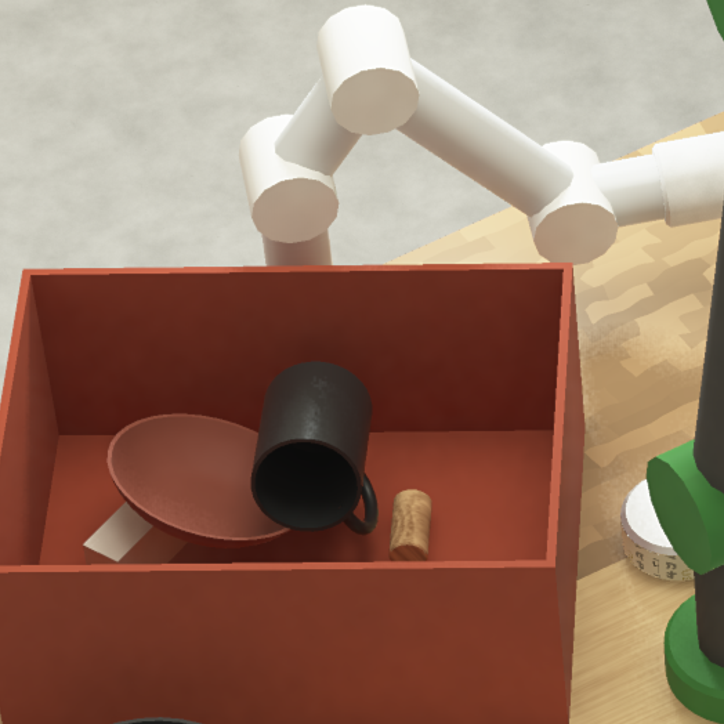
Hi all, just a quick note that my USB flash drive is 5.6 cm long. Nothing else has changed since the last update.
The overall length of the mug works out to 12 cm.
